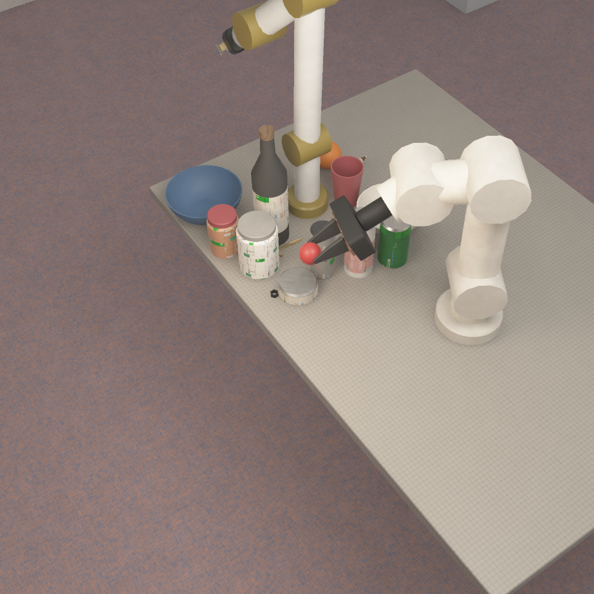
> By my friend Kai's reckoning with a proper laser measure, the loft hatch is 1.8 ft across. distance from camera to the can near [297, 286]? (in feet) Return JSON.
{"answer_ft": 5.9}
